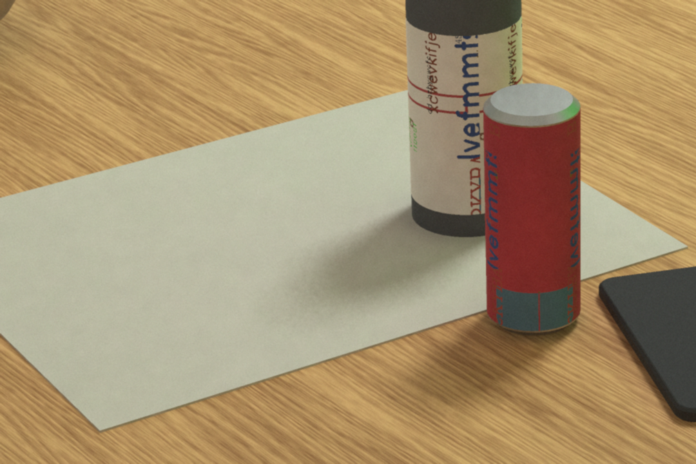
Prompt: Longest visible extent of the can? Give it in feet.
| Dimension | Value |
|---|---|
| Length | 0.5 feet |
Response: 0.5

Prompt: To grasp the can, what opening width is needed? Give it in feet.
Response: 0.2

